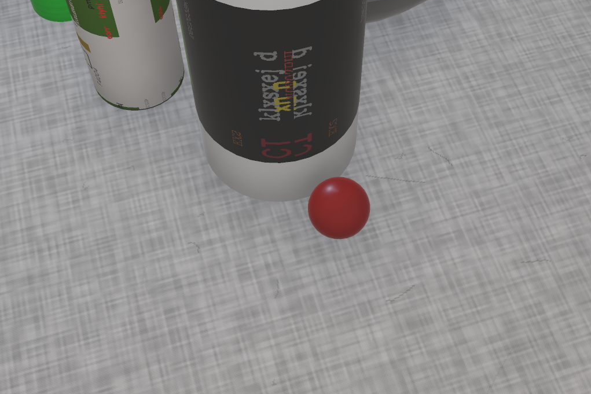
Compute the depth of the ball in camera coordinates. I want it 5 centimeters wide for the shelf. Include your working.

True size ≈ 3.2 cm
Endpoints: (308, 207), (369, 207)
Apparent size = 369 - 308 = 61 px
Focal length ≈ 890 px
Depth = focal length * true size / apparent size = 890 * 3.2 / 61 = 46.7 cm
